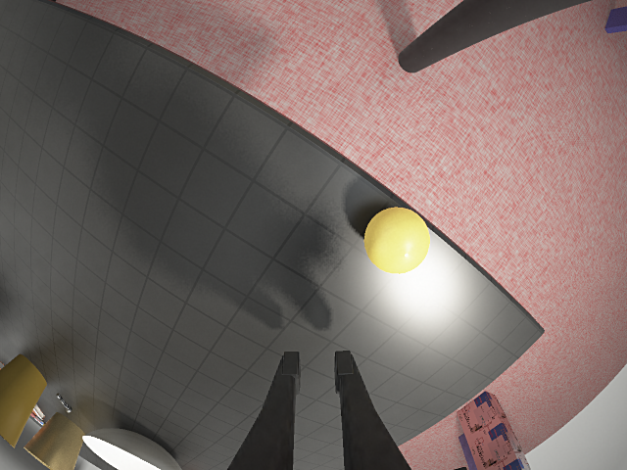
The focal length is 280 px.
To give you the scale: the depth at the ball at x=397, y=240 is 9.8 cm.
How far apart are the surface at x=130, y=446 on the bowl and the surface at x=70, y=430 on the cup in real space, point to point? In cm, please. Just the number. 21.9
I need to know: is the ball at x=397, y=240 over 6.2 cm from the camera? Yep
